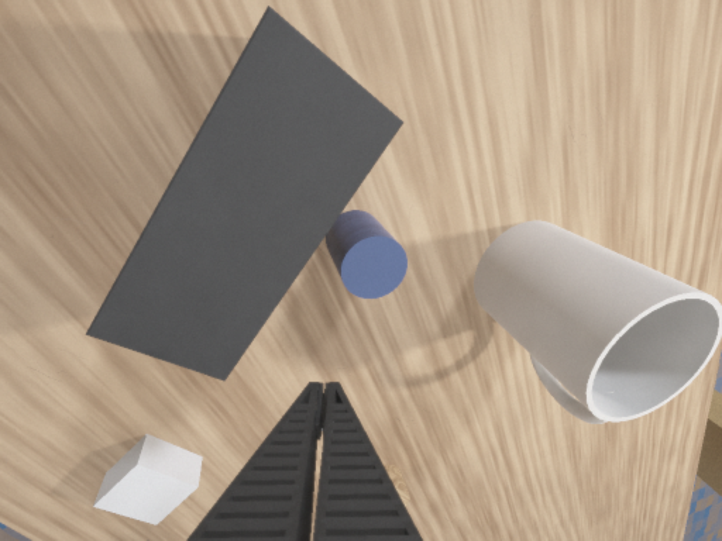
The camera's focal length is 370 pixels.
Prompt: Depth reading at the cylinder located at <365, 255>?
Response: Roughly 18.1cm from the viewpoint.

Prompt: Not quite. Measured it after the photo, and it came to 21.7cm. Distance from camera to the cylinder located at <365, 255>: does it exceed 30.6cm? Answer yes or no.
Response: No

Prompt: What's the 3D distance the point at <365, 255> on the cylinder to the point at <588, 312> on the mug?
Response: It comes to 13.2cm.

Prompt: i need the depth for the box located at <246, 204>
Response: The depth is 14.5cm.

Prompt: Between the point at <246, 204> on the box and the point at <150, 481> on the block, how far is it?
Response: I get 25.7cm.

